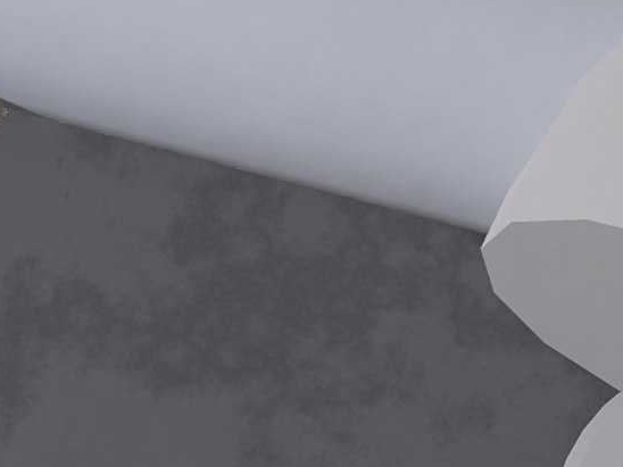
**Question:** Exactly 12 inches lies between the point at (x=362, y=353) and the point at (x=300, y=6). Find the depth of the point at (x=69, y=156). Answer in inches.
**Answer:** 30.4 inches from the camera.

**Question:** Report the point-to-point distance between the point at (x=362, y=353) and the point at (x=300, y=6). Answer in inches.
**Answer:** Based on your figure, 12 inches.

